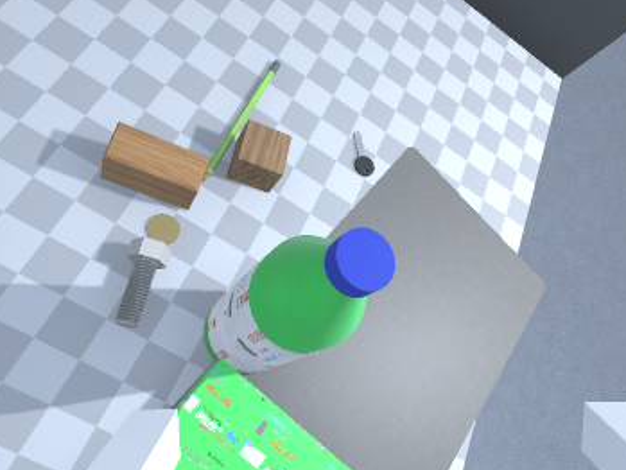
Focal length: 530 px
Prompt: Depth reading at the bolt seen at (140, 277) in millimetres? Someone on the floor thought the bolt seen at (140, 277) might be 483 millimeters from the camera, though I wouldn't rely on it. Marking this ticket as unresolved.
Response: 371 millimeters

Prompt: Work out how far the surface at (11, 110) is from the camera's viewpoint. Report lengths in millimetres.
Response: 394 millimeters

